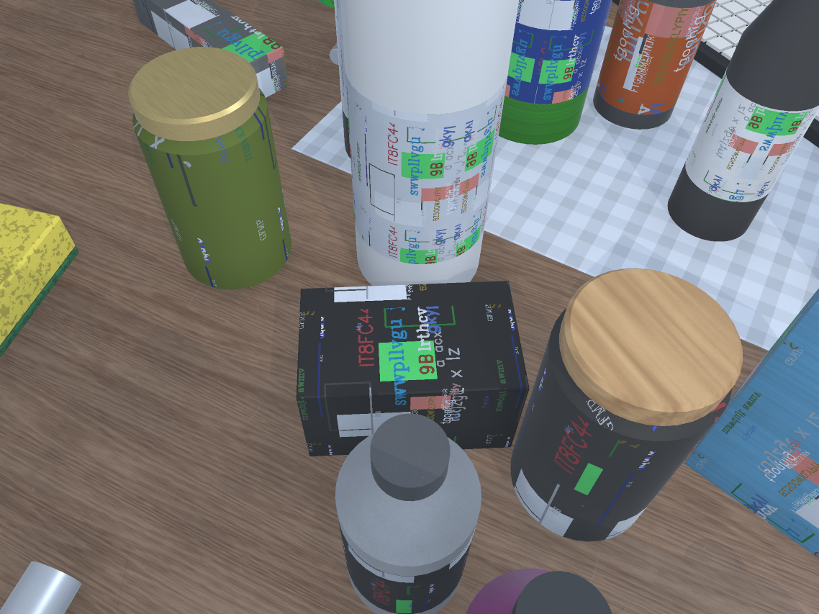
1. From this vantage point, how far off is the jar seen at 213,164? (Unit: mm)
378 millimeters.
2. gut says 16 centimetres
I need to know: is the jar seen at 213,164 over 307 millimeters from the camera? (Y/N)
Y.
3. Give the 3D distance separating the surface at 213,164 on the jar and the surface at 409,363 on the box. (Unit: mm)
155 millimeters.
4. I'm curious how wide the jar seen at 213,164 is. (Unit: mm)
73 millimeters.
